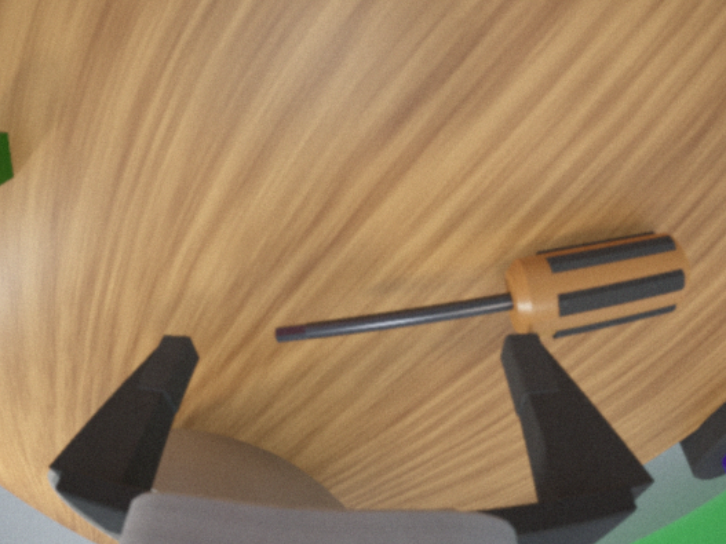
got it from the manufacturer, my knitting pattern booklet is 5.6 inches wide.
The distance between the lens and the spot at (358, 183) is 4 inches.
